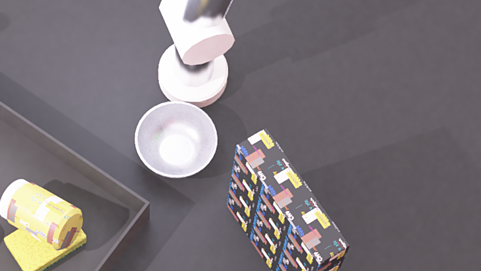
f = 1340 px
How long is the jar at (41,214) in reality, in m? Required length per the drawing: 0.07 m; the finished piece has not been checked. around 0.13 m
